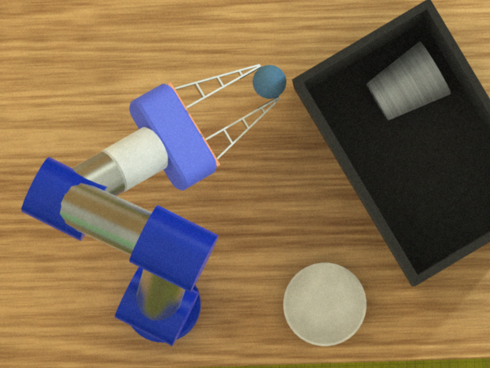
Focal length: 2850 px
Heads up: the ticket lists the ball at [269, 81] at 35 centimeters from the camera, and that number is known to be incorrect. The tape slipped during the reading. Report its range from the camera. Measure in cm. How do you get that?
True size ~ 4.2 cm
Edge pixels: (252, 81), (286, 81)
Size in pixels = 286 - 252 = 34 px
Depth = focal length * true size / size in pixels = 2850 * 4.2 / 34 = 352.1 cm
